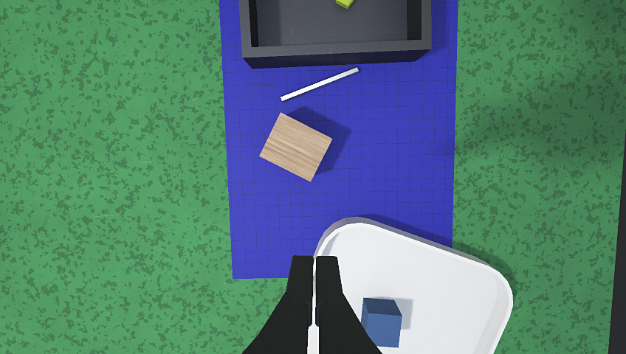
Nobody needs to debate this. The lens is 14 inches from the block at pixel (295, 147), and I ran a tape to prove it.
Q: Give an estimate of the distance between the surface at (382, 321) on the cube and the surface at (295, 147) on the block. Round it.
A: 8 inches
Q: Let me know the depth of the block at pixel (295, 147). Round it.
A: 14 inches
